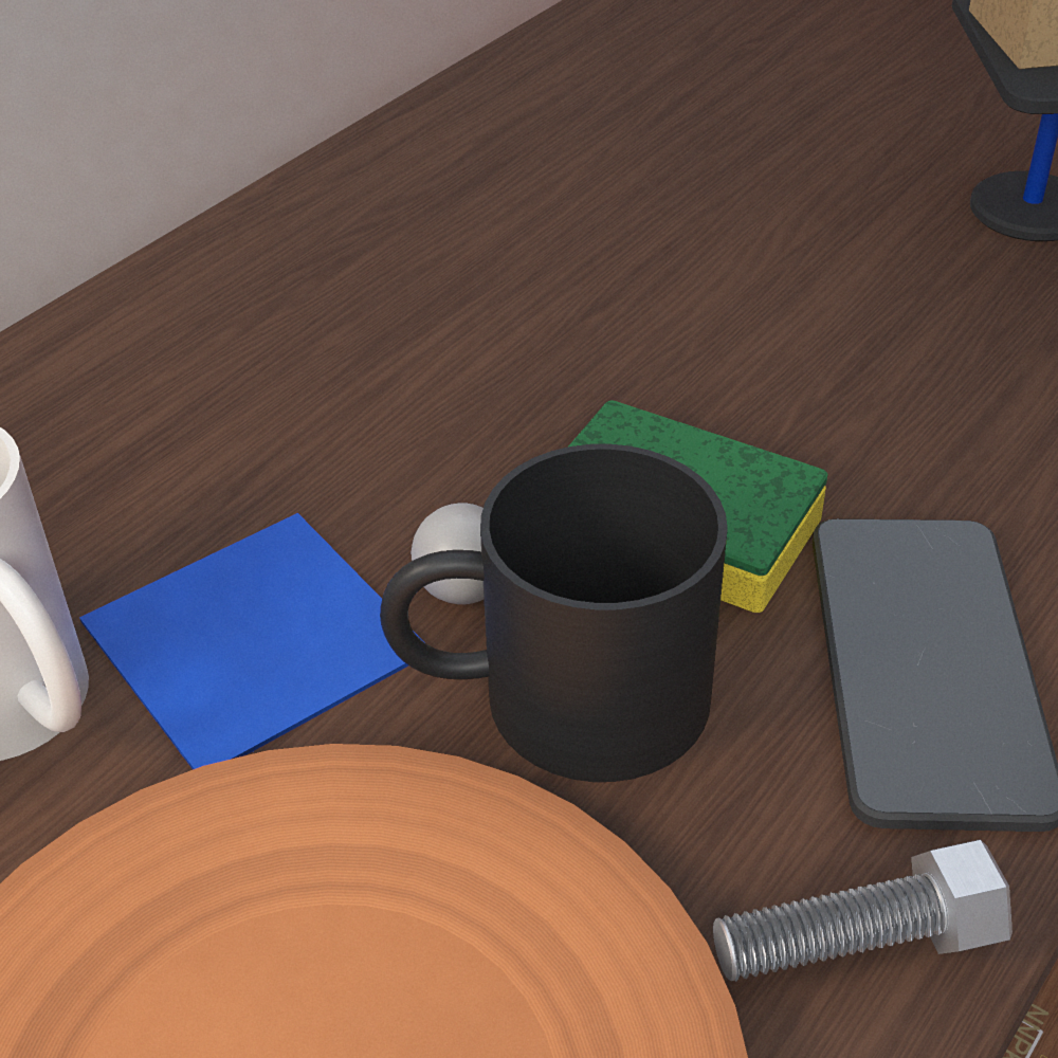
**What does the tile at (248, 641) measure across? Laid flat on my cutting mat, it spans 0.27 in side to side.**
I think there's been a mix-up: it looks like 3.9 in, not 0.27 in.

